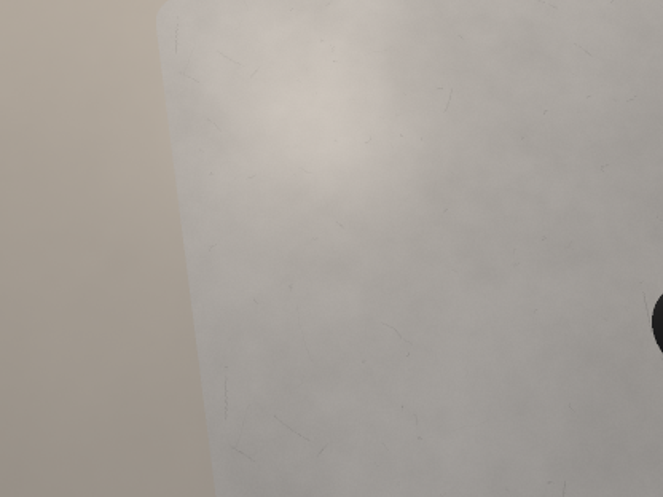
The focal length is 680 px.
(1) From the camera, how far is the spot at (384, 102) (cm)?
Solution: approximately 34 centimetres
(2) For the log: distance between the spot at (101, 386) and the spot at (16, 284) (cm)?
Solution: approximately 7 centimetres
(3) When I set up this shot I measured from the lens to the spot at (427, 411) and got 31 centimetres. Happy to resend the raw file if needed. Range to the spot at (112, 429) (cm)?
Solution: approximately 32 centimetres
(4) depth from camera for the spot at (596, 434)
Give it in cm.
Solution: approximately 30 centimetres
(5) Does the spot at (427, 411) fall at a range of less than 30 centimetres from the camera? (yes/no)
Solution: no
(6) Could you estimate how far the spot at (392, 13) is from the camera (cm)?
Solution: approximately 37 centimetres
